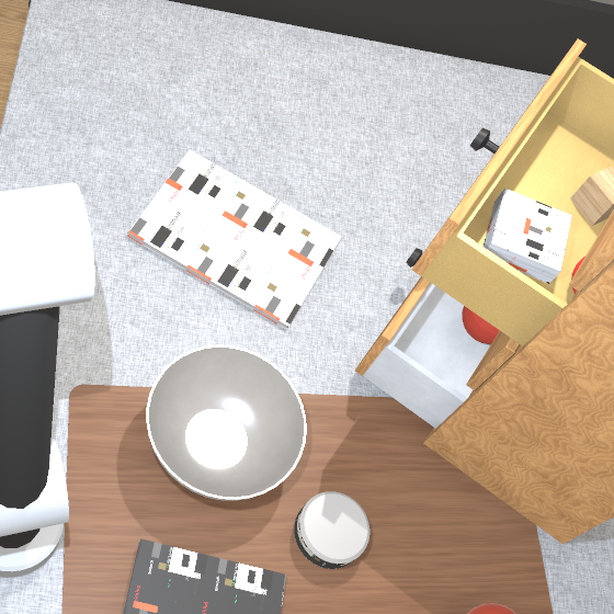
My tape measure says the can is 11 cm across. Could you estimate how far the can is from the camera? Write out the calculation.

Real size = 11.0 cm (from the question)
Edge pixels: (305, 504), (357, 556)
Size in pixels = √((357 - 305)² + (556 - 504)²) = 74 px
Focal length ≈ 1040 px
Depth = focal length × real size / size in pixels = 1040 × 11.0 / 74 = 154.6 cm
